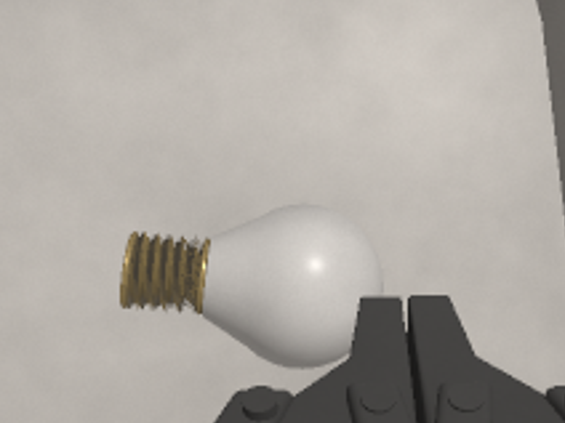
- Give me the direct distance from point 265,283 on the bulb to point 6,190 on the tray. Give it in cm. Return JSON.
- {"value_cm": 10.5}
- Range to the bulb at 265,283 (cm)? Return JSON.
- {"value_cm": 23.6}
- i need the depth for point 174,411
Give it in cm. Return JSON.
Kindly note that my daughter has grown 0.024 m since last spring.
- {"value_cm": 29.6}
